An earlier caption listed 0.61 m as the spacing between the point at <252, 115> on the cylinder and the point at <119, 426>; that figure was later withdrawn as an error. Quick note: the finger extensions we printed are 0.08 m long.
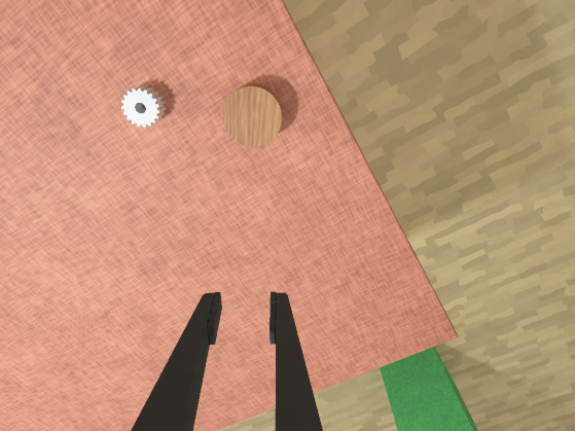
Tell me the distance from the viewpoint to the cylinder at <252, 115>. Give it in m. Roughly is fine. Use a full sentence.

The z-distance from the camera to the cylinder at <252, 115> is 0.34 m.

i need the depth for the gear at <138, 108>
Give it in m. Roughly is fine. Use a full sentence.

The camera is separated from the gear at <138, 108> by 0.35 m.

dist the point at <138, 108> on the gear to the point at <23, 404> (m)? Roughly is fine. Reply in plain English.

Straight-line distance, the point at <138, 108> on the gear to the point at <23, 404>: 0.54 m.

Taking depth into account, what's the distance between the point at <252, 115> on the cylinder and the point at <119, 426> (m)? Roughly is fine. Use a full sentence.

Going straight from the point at <252, 115> on the cylinder to the point at <119, 426> covers 0.57 m.

